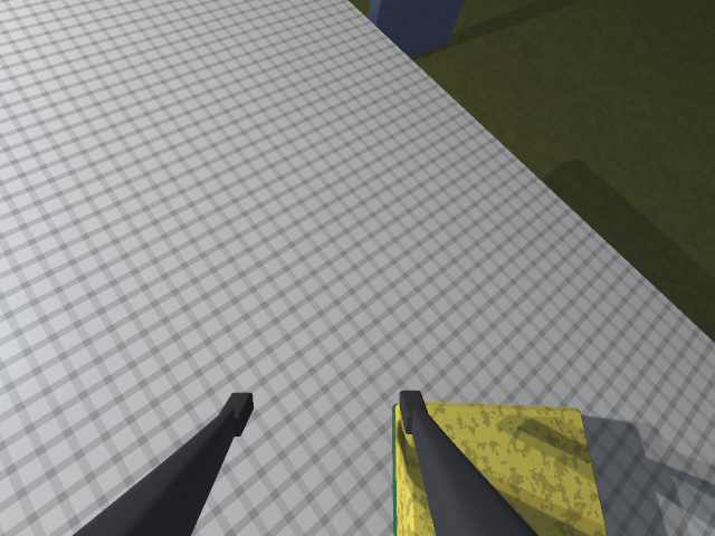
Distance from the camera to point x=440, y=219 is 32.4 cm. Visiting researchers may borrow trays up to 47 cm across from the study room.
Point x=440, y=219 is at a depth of 32.4 cm.
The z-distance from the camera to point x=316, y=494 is 22.1 cm.
